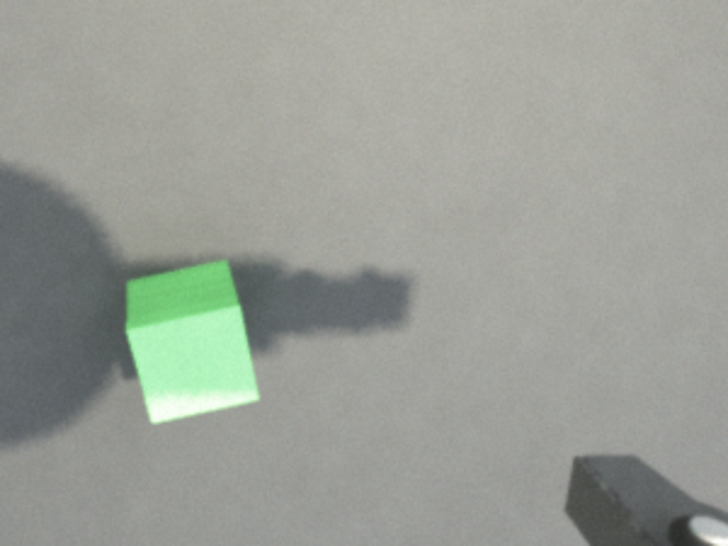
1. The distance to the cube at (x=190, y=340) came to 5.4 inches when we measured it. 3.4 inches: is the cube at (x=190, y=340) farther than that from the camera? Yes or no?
Yes
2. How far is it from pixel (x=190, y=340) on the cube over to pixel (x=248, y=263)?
1.1 inches
